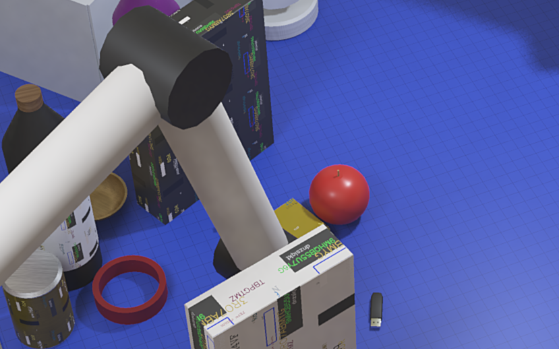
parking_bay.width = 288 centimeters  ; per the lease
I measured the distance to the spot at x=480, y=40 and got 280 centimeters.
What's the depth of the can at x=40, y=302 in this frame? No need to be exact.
It's 232 centimeters away.
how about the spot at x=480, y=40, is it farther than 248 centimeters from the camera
Yes.
